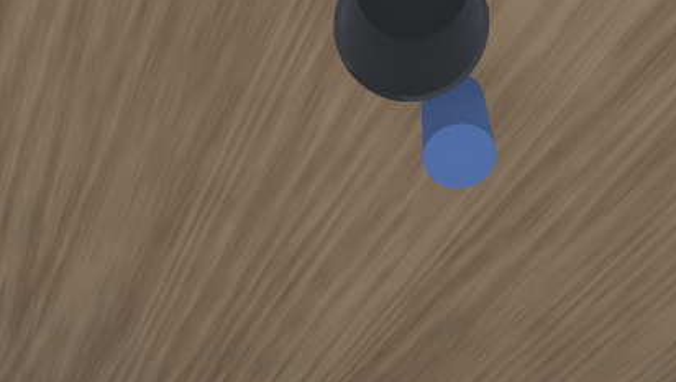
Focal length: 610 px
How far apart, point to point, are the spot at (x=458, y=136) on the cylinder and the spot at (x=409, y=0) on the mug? 4 inches
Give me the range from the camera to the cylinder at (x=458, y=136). 13 inches
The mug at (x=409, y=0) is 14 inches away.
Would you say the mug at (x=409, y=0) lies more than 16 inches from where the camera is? no
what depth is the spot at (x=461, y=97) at 14 inches
